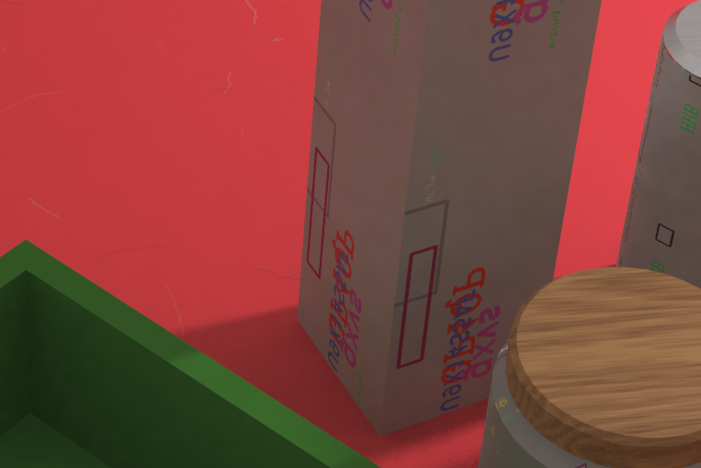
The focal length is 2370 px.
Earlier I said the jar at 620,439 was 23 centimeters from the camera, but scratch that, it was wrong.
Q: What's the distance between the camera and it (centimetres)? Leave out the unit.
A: 70.9
